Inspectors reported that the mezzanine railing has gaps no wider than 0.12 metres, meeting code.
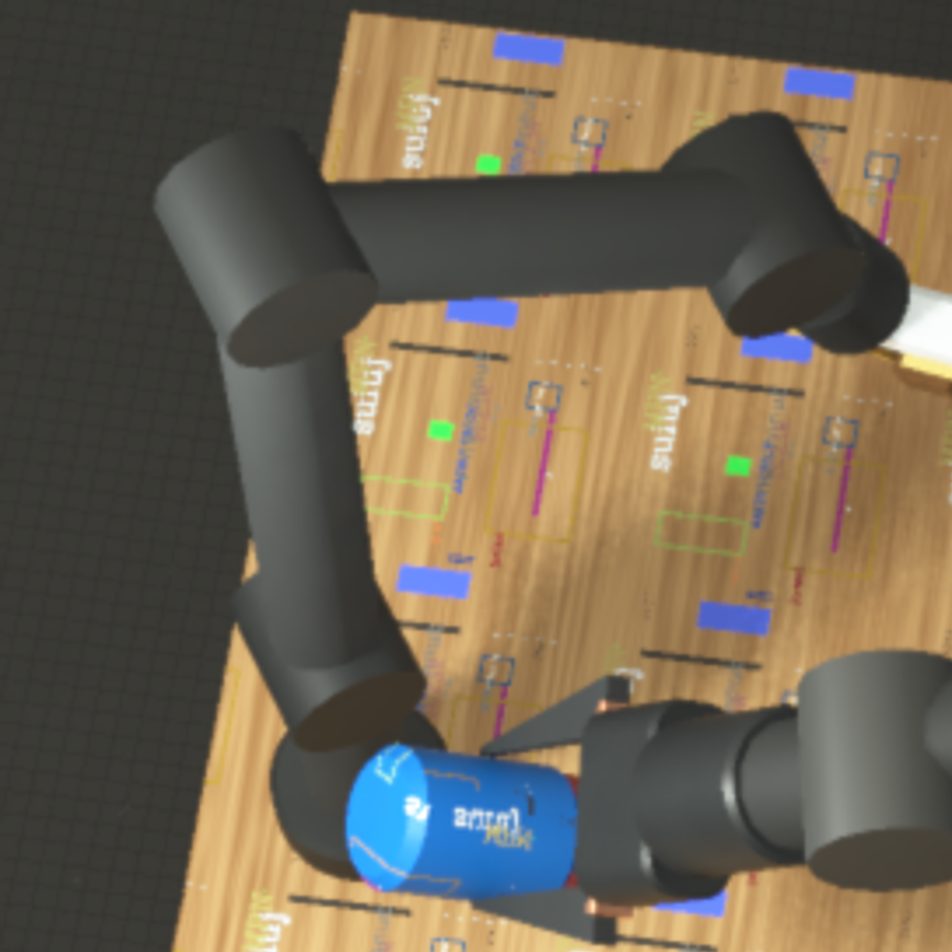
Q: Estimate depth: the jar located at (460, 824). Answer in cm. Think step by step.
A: Real size ~ 6.3 cm
Opposite edges: (456, 896), (472, 757)
Apparent size = sqrt((472 - 456)**2 + (896 - 757)**2) = 140 px
Focal length ~ 6590 px
Depth = focal length * real size / apparent size = 6590 * 6.3 / 140 = 296.6 cm
